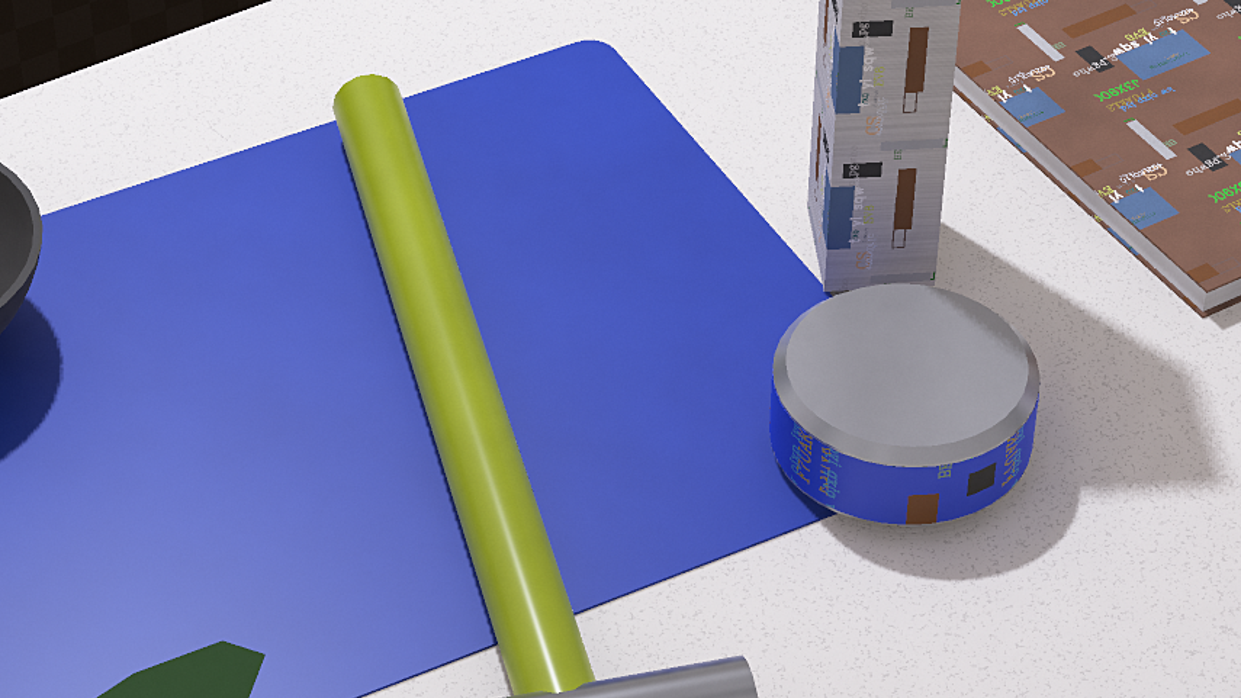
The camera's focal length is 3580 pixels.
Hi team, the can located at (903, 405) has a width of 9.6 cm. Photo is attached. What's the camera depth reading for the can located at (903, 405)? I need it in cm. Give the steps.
True size = 9.6 cm (given)
Edge pixels: (770, 395), (1035, 414)
Size in the image = √((1035 − 770)² + (414 − 395)²) = 266 px
Distance from the camera = focal length × true size ÷ size in the image = 3580 × 9.6 ÷ 266 = 129.2 cm
